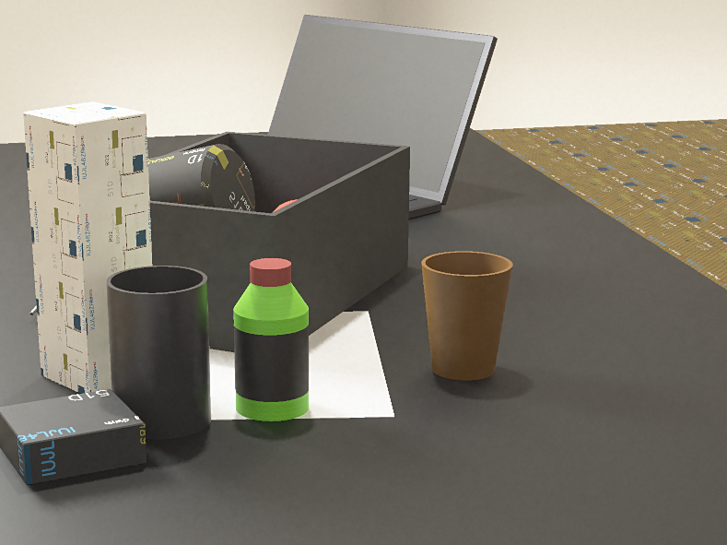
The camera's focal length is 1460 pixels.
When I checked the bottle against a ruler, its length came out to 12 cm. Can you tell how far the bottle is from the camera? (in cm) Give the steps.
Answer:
Actual span = 12.0 cm (as stated)
Edge pixels: (271, 258), (271, 420)
Span in the image = 420 − 258 = 162 px
Depth = focal length × actual span ÷ span in the image = 1460 × 12.0 ÷ 162 = 108.1 cm
